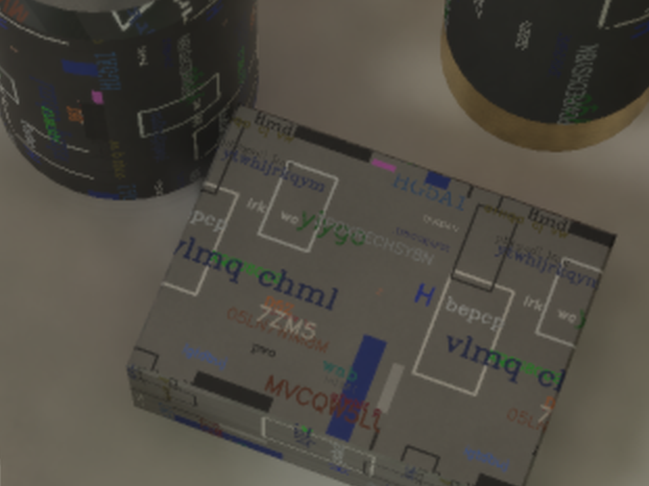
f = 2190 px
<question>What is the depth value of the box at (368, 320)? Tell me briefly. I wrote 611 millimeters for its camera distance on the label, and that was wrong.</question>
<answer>About 472 millimeters.</answer>
